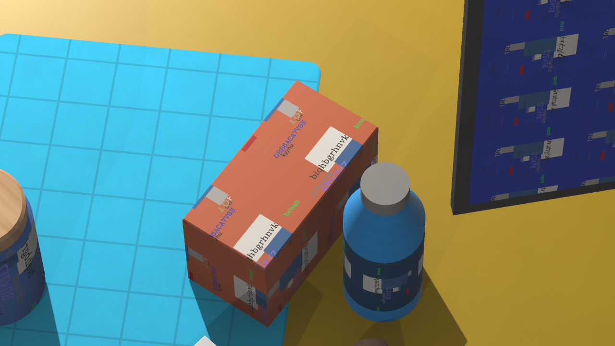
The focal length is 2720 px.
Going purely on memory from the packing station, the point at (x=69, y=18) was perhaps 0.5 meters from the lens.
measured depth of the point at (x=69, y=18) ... 1.9 meters
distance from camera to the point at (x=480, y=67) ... 1.5 meters
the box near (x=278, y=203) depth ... 1.7 meters
